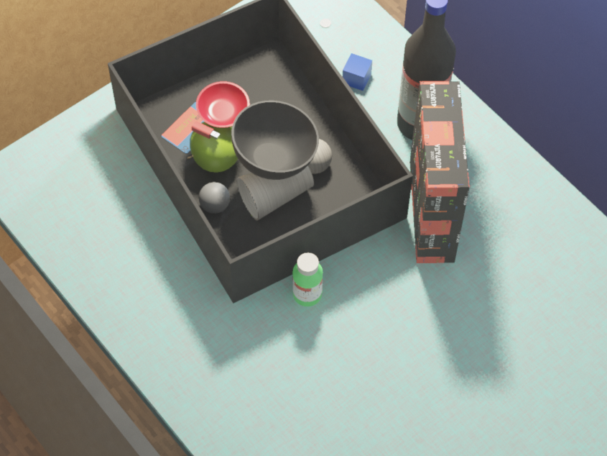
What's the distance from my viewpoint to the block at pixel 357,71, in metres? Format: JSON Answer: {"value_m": 2.27}
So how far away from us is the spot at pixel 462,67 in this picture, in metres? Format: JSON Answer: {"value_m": 2.76}
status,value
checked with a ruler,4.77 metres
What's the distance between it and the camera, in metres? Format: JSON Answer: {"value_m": 4.77}
